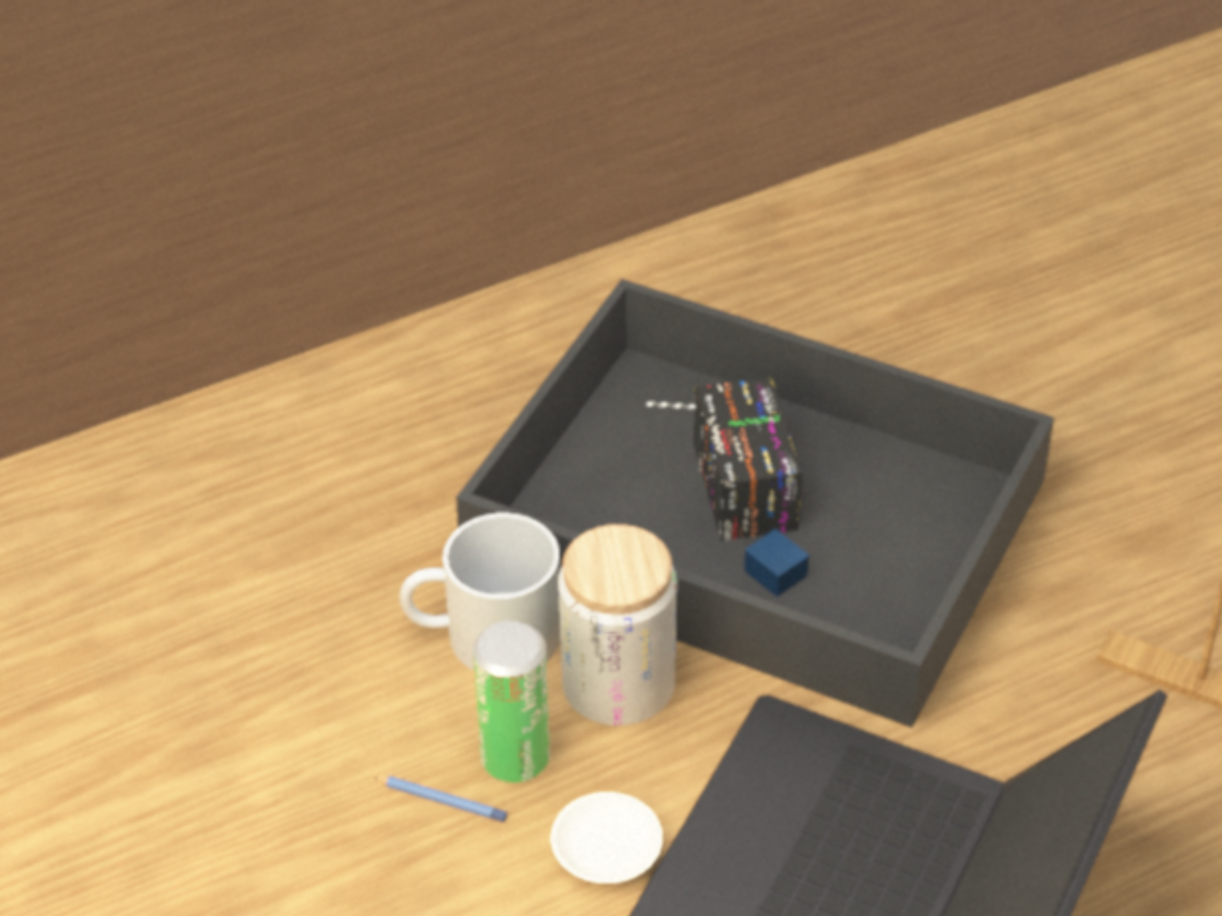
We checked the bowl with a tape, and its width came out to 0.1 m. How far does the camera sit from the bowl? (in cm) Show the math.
True size: about 10.0 cm, as given
Edge pixels: (553, 837), (660, 837)
Size in pixels = 660 - 553 = 107 px
Focal length: about 2480 px
Distance from the camera = focal length * true size / size in pixels = 2480 * 10.0 / 107 = 231.8 cm
